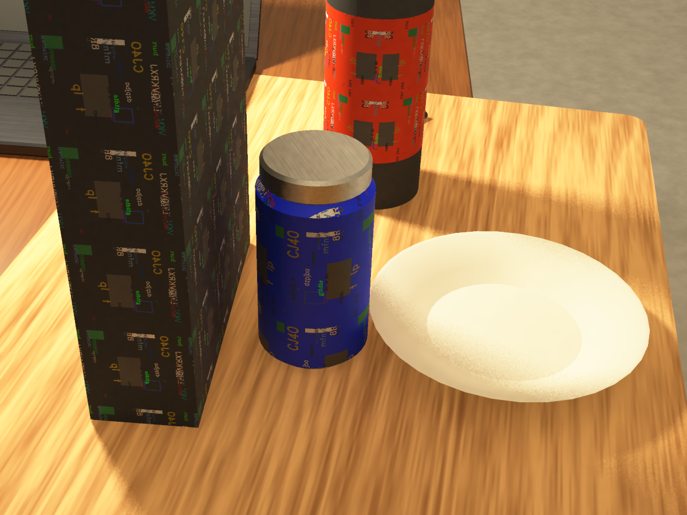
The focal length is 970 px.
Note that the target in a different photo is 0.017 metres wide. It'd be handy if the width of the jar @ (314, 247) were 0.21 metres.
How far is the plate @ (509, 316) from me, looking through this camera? 0.63 metres
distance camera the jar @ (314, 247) 0.53 metres
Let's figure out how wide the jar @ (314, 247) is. 0.07 metres
